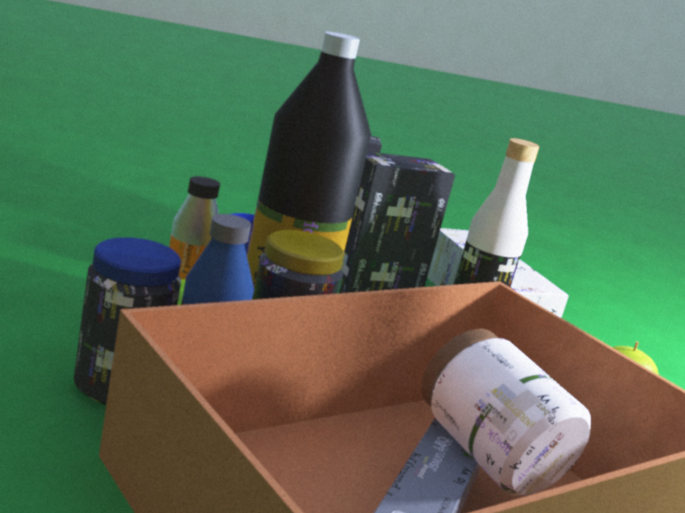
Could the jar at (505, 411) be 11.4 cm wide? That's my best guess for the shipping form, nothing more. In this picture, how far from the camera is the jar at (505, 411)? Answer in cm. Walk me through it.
Real span ≈ 8.1 cm
Edge pixels: (464, 449), (542, 371)
Apparent span = √((542 − 464)² + (449 − 371)²) = 110 px
Focal length ≈ 860 px
Depth = focal length × real span / apparent span = 860 × 8.1 / 110 = 63.3 cm
